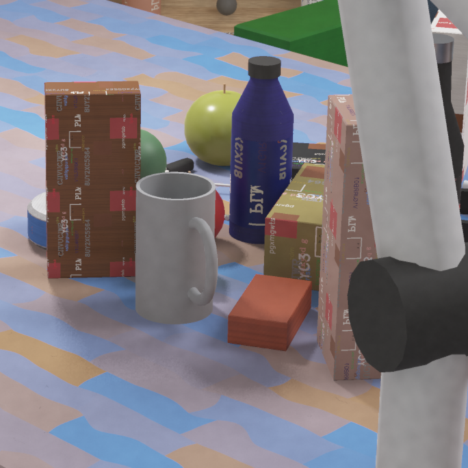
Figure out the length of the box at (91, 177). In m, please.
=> 0.18 m.
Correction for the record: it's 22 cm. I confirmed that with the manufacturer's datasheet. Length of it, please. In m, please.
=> 0.22 m.
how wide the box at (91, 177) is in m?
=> 0.1 m.
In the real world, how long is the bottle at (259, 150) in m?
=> 0.22 m.
